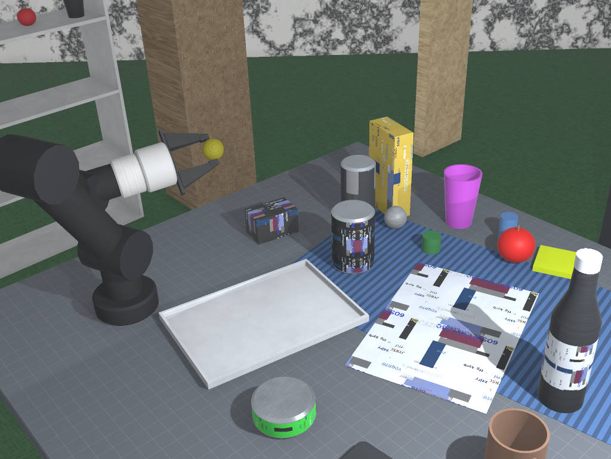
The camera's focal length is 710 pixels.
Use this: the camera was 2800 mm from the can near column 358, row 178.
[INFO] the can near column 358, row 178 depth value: 2800 mm
